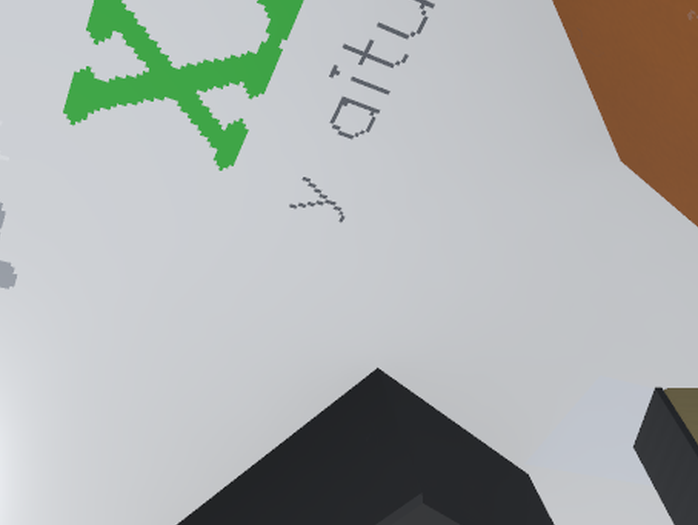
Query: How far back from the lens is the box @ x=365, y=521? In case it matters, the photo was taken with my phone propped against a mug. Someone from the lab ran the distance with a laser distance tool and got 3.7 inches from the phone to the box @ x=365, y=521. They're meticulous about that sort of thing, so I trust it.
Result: It's 3.7 inches, as stated.
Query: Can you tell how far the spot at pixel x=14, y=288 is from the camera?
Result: That's 3.4 inches.
